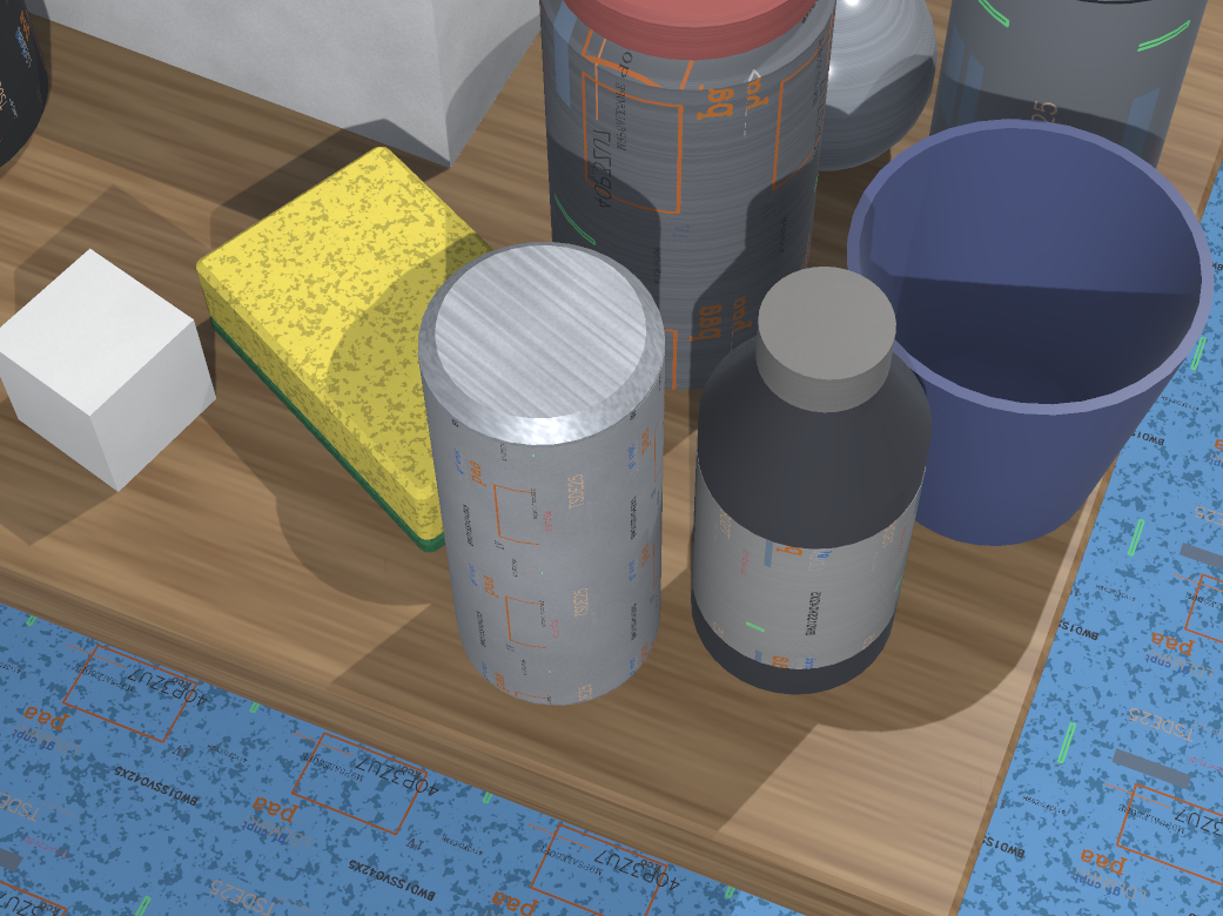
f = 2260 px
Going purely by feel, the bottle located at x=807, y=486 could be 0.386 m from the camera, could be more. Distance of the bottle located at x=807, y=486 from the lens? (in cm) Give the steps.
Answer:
Actual span ≈ 5.2 cm
Edge pixels: (696, 474), (921, 486)
Apparent span = √((921 − 696)² + (486 − 474)²) = 225 px
Distance = focal length × actual span ÷ apparent span = 2260 × 5.2 ÷ 225 = 52.2 cm
